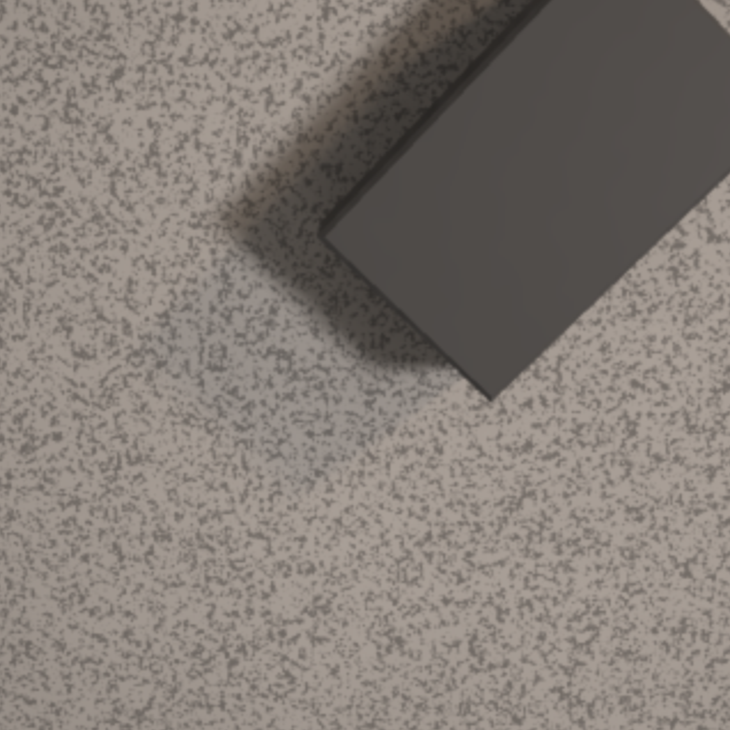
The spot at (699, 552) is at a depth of 29 centimeters.
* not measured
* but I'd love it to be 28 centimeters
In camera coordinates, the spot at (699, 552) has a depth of 29 centimeters.
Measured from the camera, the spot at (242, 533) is 29 centimeters away.
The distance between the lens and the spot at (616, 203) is 23 centimeters.
